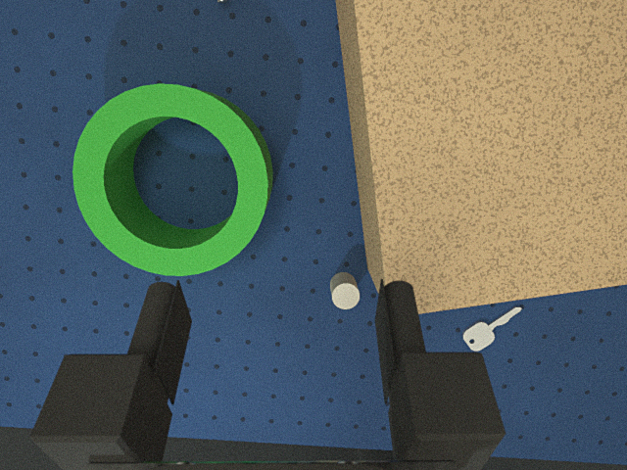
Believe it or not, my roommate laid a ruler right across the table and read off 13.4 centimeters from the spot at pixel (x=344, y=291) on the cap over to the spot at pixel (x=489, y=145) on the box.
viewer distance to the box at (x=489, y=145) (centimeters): 22.6
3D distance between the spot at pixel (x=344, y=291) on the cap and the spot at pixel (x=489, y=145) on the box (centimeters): 13.4
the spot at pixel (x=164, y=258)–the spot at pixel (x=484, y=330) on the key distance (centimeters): 23.2
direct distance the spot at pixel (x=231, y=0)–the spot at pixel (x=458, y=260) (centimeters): 20.6
